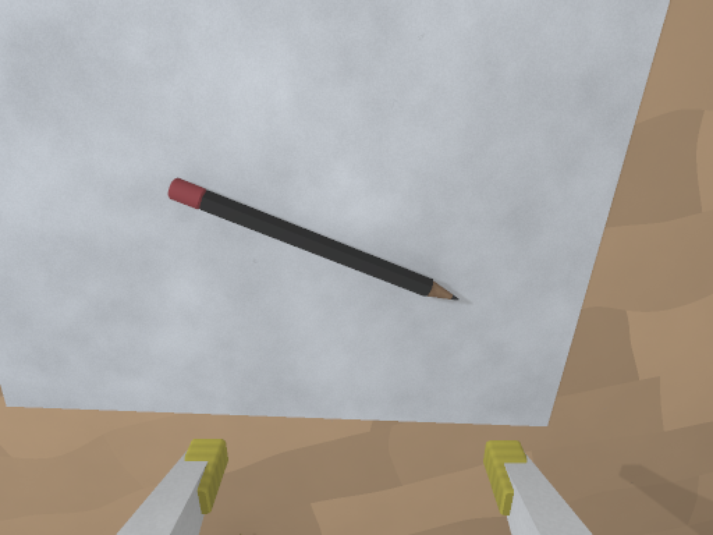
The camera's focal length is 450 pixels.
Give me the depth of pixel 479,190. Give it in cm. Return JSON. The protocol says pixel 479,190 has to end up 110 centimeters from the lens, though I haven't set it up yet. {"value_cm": 20.8}
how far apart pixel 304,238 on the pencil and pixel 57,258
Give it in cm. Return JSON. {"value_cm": 12.1}
